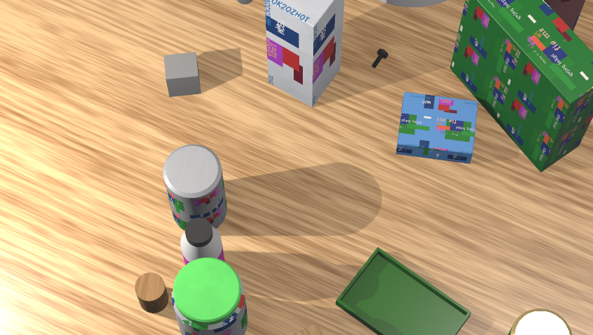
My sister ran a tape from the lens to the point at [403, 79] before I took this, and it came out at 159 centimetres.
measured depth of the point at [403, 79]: 159 centimetres
